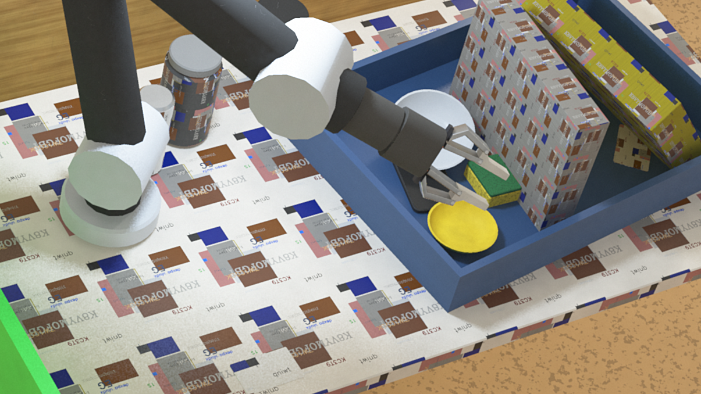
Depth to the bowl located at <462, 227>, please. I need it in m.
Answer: 3.12 meters
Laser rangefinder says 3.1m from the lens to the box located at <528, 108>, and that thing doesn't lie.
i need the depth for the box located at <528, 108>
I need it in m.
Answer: 3.1 meters
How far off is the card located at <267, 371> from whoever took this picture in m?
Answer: 2.88 meters
